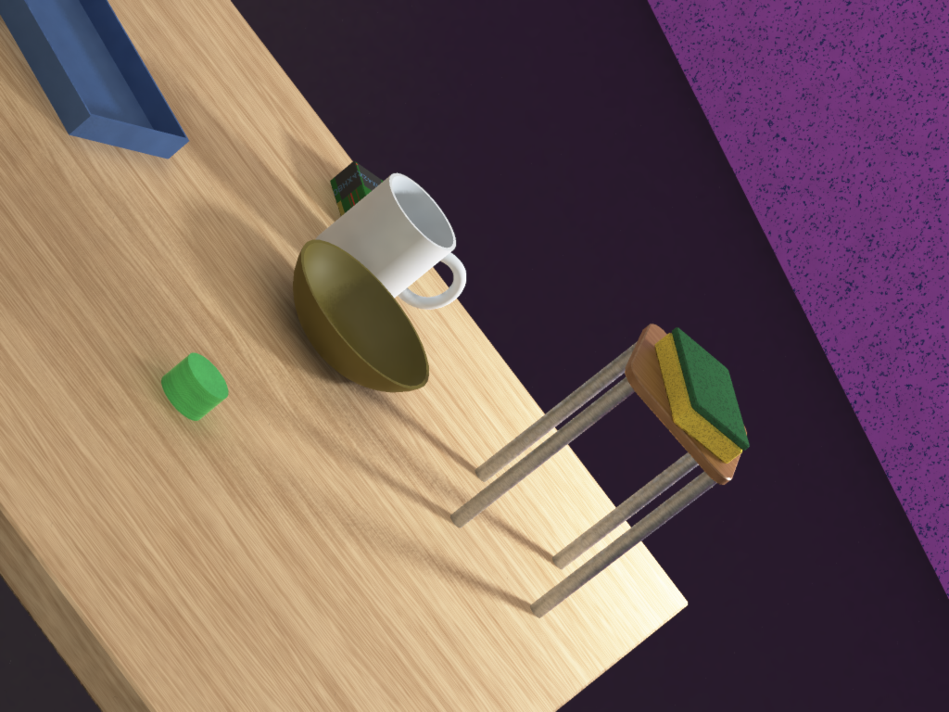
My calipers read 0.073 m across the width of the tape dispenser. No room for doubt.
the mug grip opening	0.1 m.
